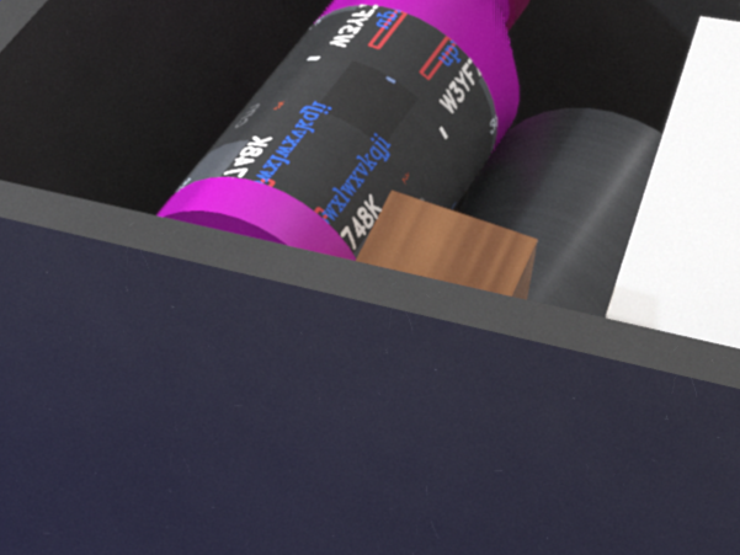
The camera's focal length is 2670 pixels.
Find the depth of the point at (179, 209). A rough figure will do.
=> The point at (179, 209) sits about 70 centimeters away.
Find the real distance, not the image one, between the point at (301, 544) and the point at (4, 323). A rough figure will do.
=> Close to 9 centimeters.
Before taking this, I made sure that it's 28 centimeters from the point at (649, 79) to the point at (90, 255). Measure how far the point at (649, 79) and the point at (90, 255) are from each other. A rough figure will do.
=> Straight line: 28 centimeters.
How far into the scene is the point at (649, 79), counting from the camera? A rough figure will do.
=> 87 centimeters from the camera.
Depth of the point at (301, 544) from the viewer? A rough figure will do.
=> It's 69 centimeters away.
